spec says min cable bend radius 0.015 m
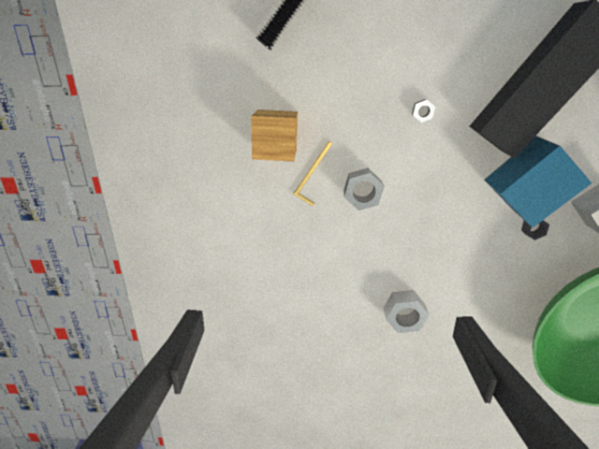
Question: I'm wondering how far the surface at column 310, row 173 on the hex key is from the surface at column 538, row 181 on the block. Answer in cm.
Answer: 19

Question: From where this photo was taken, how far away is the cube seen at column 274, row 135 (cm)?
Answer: 31.5

